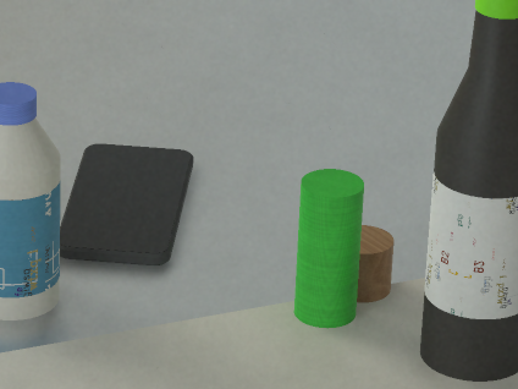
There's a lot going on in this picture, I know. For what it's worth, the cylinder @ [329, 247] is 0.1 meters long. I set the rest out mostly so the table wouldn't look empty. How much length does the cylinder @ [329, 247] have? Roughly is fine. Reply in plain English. 0.1 meters end to end.
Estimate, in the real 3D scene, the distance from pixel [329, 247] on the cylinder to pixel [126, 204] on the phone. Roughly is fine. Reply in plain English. I get 0.2 meters.
